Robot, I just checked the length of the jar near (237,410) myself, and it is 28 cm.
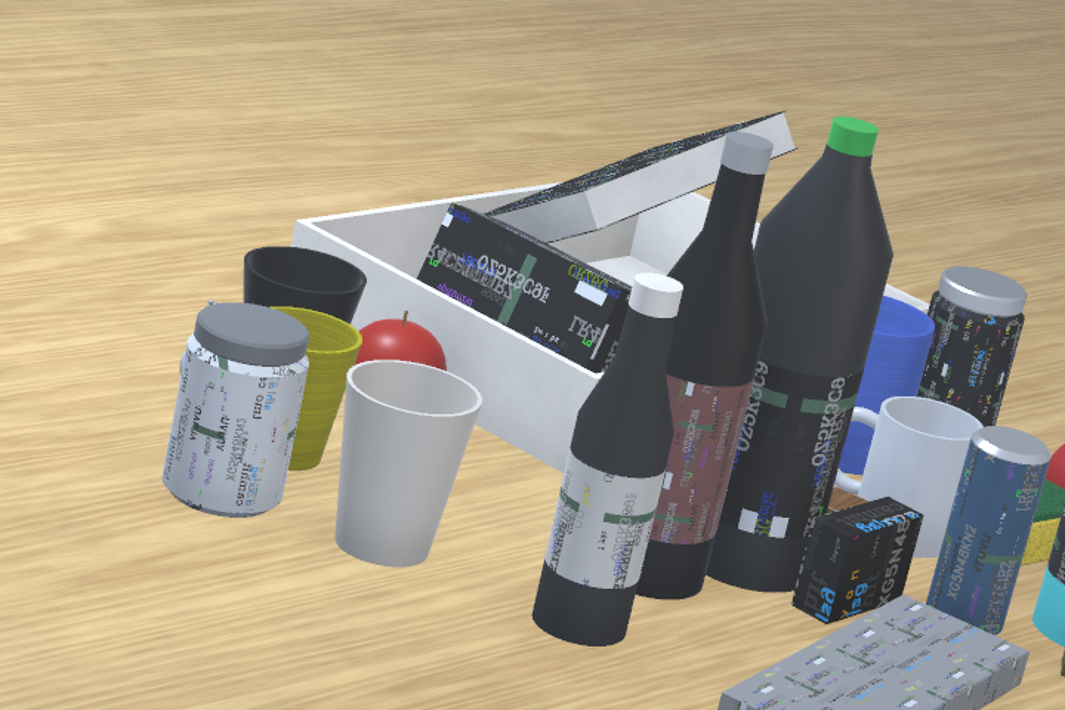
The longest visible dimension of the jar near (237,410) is 28 cm.
